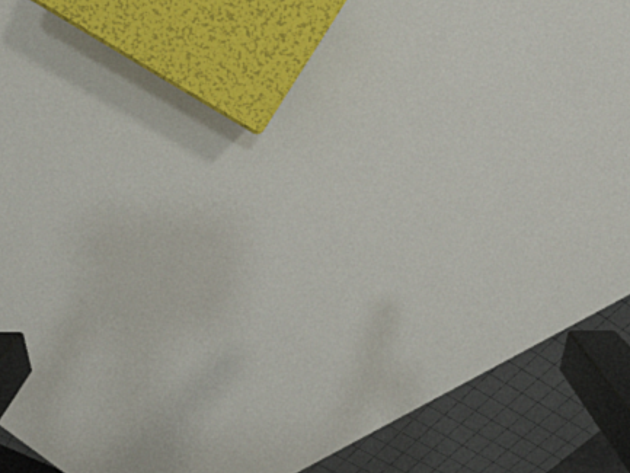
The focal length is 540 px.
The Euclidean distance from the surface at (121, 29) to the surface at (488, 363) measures 22 centimeters.
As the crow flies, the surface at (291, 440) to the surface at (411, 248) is 13 centimeters.
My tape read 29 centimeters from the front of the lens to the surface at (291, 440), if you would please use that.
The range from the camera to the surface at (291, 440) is 29 centimeters.
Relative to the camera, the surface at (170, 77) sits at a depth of 17 centimeters.
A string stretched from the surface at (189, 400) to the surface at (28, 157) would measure 14 centimeters.
